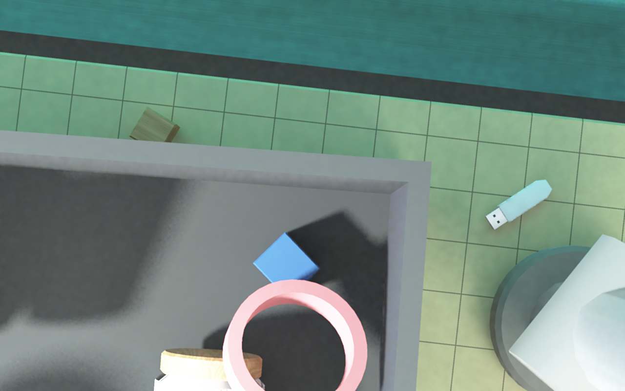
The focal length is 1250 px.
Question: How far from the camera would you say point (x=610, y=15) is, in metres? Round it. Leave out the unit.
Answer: 1.08

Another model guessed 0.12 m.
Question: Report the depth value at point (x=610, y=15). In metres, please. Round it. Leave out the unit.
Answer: 1.08

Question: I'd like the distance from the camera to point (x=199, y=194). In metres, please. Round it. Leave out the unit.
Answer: 0.91

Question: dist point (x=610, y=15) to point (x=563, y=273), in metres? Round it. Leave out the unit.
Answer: 0.3

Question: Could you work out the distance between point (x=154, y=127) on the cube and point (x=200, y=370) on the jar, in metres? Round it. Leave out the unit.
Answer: 0.18

